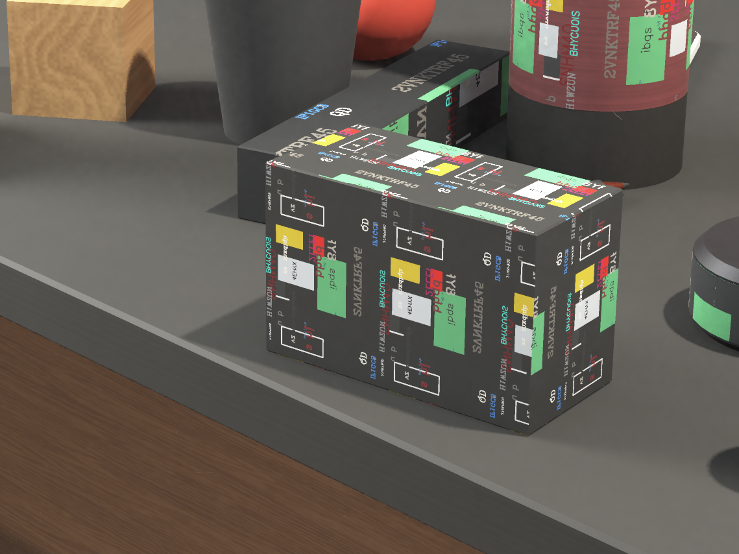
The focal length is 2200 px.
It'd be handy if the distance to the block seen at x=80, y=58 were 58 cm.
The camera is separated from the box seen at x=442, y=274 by 81.3 cm.
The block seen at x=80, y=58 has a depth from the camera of 113.4 cm.
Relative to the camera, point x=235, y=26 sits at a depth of 107.9 cm.
